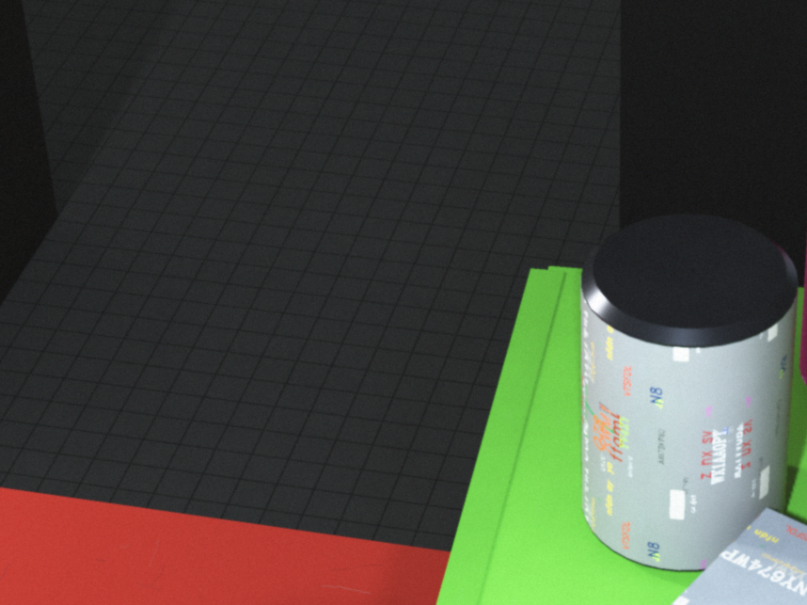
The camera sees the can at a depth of 82.5 cm.
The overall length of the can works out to 12.6 cm.
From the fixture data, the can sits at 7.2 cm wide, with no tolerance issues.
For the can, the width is 7.2 cm.
